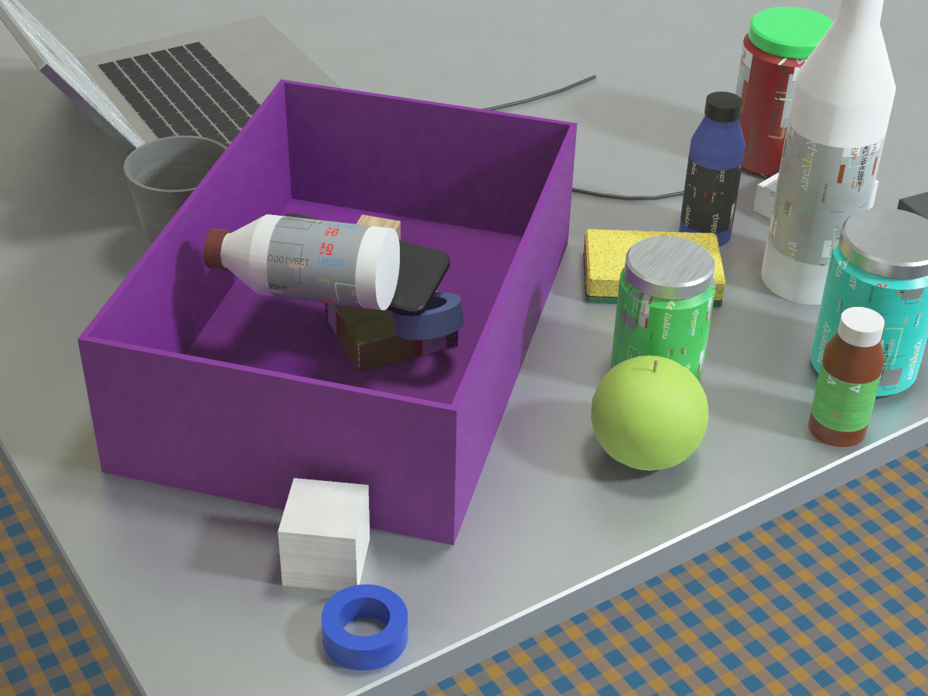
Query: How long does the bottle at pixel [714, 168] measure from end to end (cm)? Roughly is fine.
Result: 12
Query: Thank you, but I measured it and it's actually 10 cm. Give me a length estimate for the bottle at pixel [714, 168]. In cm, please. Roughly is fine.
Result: 10
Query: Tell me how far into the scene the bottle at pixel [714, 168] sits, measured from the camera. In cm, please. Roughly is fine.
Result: 99
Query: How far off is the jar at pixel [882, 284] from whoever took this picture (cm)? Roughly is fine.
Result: 85
